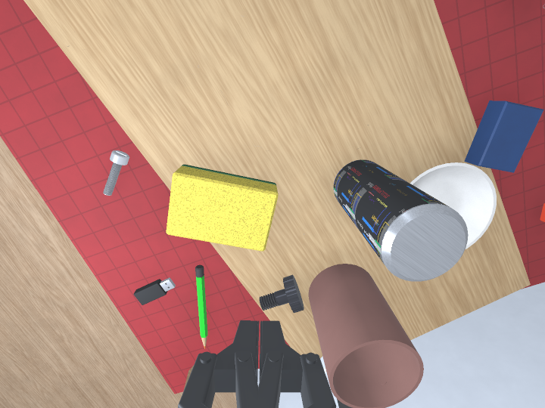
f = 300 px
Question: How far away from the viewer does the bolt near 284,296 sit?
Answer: ~12.5 inches

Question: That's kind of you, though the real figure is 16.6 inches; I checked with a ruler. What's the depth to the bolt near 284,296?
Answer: 16.6 inches

